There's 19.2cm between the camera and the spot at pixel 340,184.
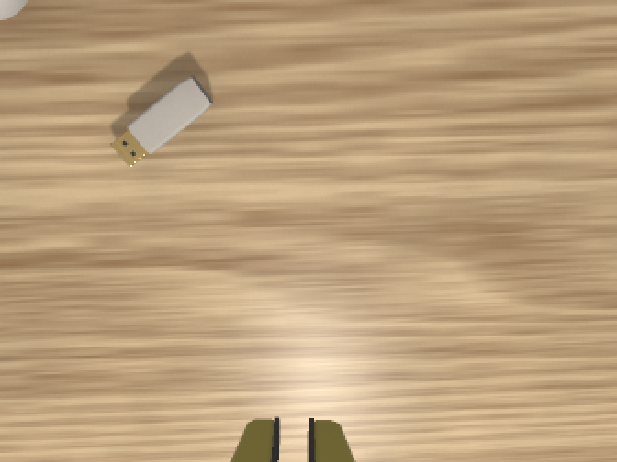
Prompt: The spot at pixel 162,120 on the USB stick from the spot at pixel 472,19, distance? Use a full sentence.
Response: The spot at pixel 162,120 on the USB stick and the spot at pixel 472,19 are 13.6cm apart.

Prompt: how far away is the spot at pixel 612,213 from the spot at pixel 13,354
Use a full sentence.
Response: The straight-line distance between the spot at pixel 13,354 and the spot at pixel 612,213 is 33.4cm.

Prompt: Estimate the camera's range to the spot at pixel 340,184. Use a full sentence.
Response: The distance from the camera to the spot at pixel 340,184 is 19.2cm.

